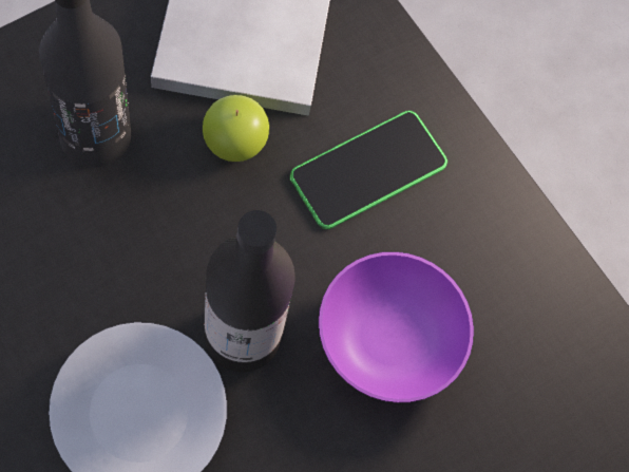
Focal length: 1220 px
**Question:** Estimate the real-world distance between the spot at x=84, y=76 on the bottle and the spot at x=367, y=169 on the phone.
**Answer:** approximately 338mm

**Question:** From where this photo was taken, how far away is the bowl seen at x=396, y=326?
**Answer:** approximately 1212mm

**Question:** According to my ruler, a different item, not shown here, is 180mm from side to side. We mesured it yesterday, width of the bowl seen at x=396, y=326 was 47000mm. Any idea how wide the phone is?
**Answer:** approximately 75mm

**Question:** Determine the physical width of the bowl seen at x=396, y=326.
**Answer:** Roughly 149mm. The 47000mm figure must have the wrong number or unit.

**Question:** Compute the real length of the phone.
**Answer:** approximately 156mm

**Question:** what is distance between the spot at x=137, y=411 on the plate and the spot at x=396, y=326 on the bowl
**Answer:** approximately 269mm

